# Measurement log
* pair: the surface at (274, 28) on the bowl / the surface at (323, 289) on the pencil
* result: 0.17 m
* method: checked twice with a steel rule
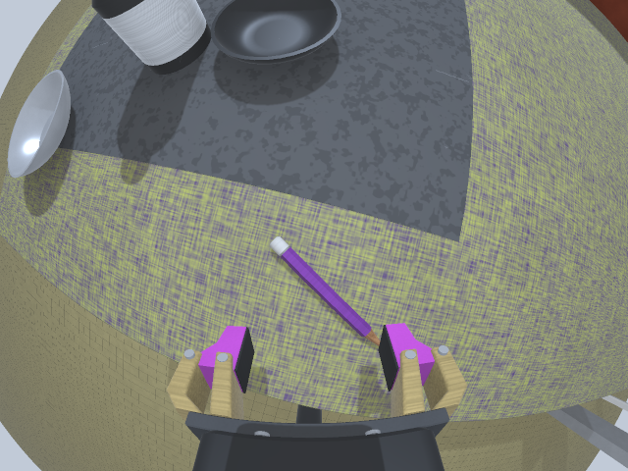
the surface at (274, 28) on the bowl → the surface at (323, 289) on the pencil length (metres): 0.17
